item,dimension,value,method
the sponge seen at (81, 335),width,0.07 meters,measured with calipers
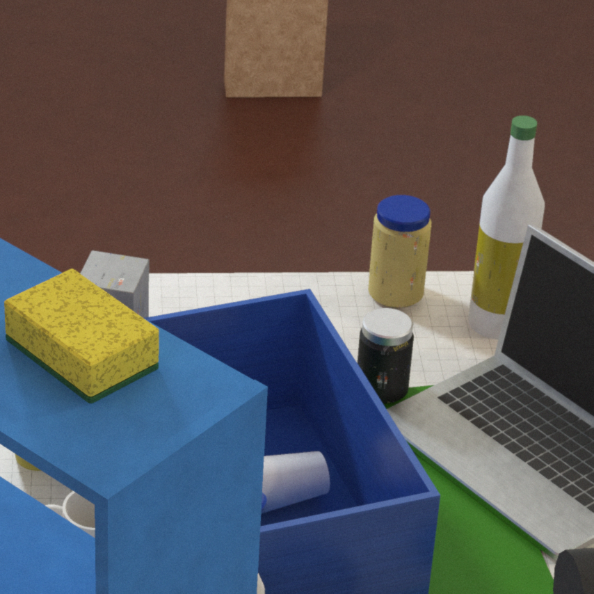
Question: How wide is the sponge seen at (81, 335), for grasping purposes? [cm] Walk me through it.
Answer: Actual span = 7.0 cm (your figure)
No estimate is needed, so the answer is 7.0 cm.
